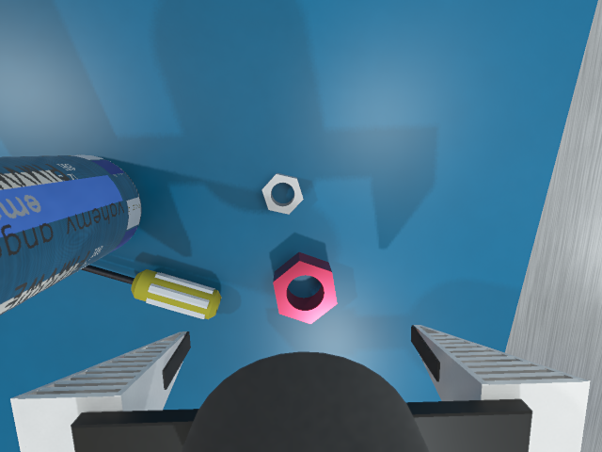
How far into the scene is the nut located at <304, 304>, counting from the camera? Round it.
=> about 0.2 metres
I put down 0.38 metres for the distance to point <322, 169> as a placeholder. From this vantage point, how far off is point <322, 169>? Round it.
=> about 0.19 metres
